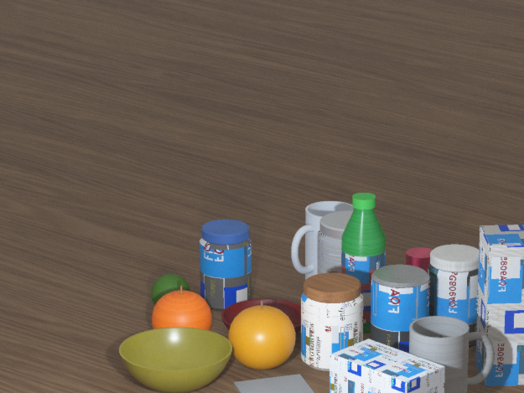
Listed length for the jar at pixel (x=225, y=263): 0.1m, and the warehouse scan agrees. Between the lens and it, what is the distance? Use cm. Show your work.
Actual size = 10.0 cm (given)
Endpoints: (225, 219), (225, 307)
Size in pixels = 307 - 219 = 88 px
Focal length ≈ 2320 px
Distance = focal length · actual size / size in pixels = 2320 · 10.0 / 88 = 263.6 cm
